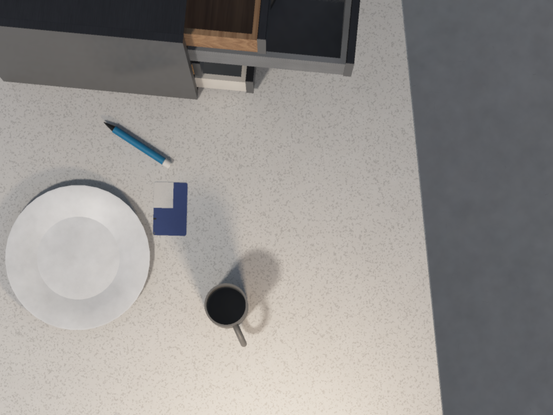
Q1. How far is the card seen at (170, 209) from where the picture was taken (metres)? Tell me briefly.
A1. The card seen at (170, 209) sits about 3.87 meters away.

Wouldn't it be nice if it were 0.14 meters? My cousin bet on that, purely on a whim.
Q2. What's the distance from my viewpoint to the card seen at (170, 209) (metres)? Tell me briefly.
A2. Looks like 3.87 meters.

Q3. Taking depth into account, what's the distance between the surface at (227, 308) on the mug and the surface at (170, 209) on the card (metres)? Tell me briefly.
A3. Looks like 0.18 meters.

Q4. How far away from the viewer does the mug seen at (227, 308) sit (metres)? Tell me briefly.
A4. About 3.85 meters from the camera.

